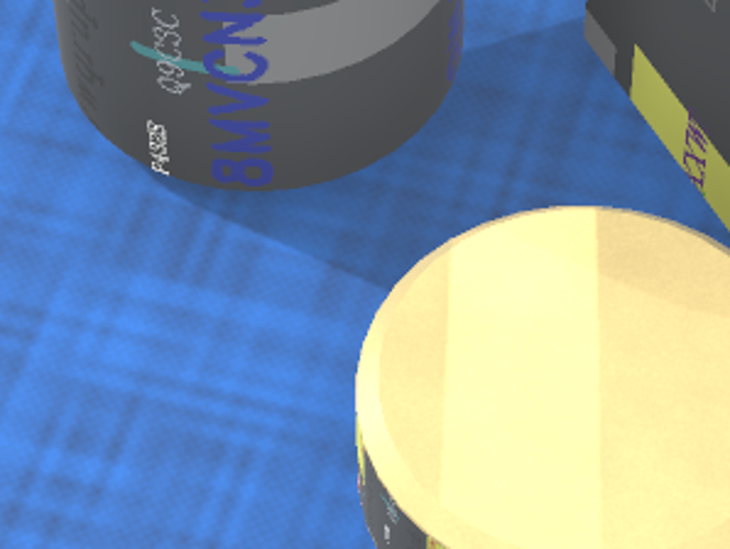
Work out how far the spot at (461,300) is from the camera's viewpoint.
Approx. 626 millimetres
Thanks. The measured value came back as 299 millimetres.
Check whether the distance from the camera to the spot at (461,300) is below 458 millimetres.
Yes
